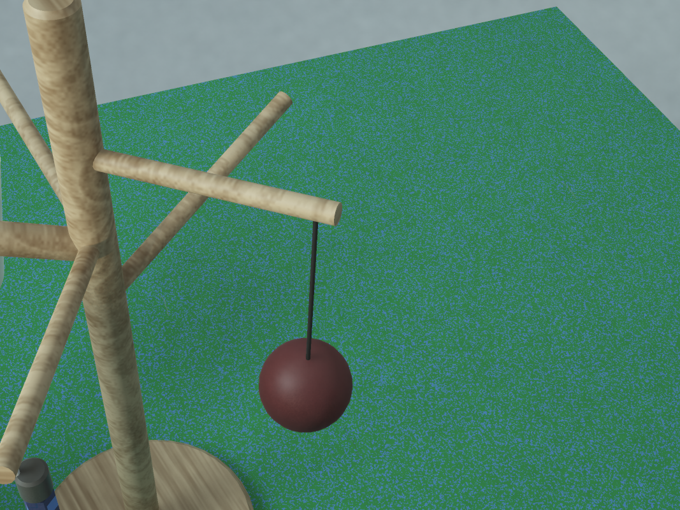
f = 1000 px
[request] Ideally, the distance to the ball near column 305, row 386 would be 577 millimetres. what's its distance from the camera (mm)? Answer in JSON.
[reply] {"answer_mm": 404}
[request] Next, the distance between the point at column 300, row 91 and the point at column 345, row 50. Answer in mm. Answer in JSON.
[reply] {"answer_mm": 1187}
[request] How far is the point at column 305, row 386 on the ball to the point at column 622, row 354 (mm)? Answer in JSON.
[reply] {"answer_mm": 376}
